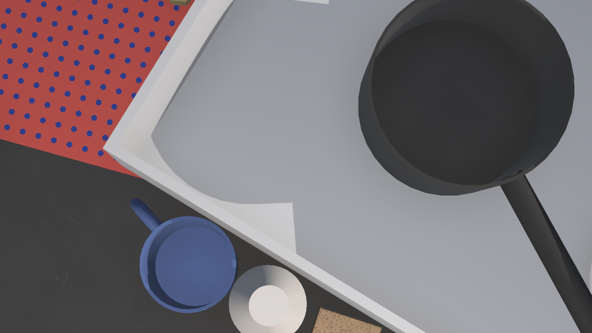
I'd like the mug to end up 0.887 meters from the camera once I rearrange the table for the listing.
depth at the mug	0.892 meters.
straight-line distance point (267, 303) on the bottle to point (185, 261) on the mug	0.188 meters.
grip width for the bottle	0.059 meters.
